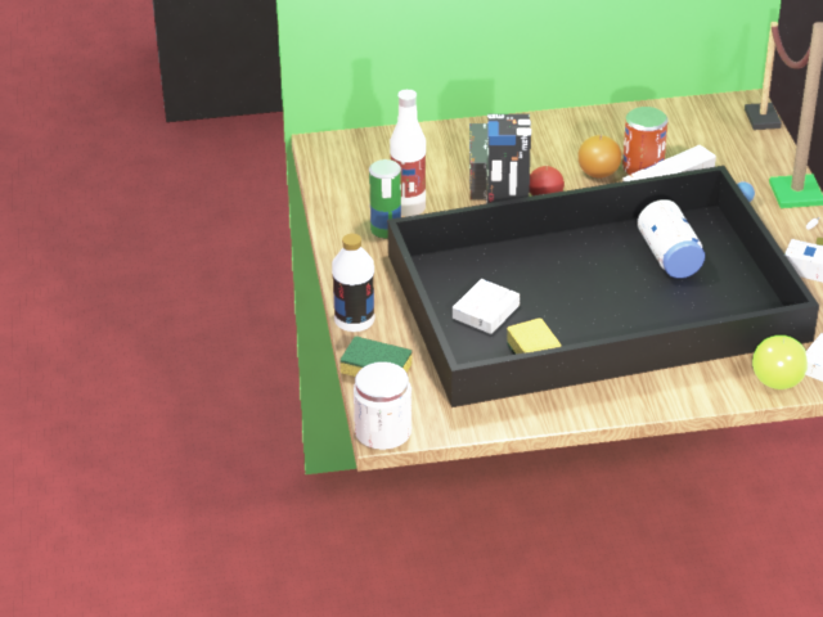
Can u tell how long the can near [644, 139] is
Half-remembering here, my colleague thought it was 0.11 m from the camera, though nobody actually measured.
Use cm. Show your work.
Depth ≈ 341.8 cm
Edges: (643, 168), (647, 107)
Size in pixels = √((647 - 643)² + (168 - 107)²) = 61 px
Focal length ≈ 1940 px
Physical size = depth · size in pixels / focal length = 341.8 · 61 / 1940 = 10.7 cm
